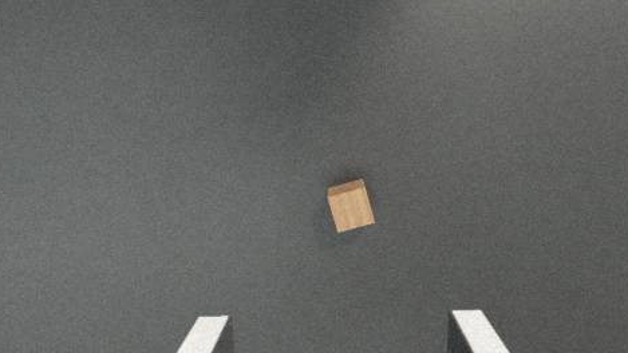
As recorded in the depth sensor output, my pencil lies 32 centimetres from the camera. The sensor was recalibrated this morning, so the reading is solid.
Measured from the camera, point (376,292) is 33.3 centimetres away.
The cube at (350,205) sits 29.1 centimetres from the camera.
